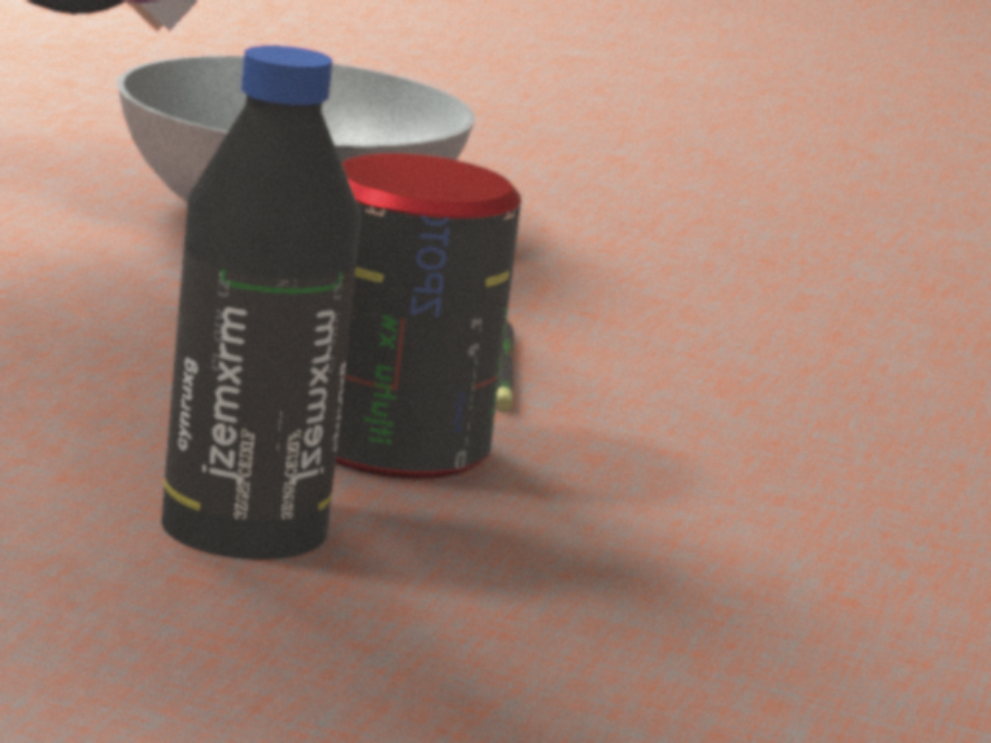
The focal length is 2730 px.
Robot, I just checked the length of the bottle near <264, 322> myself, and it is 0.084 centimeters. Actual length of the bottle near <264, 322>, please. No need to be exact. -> That 0.084 centimeters doesn't fit this picture. I'd estimate 18 centimeters.
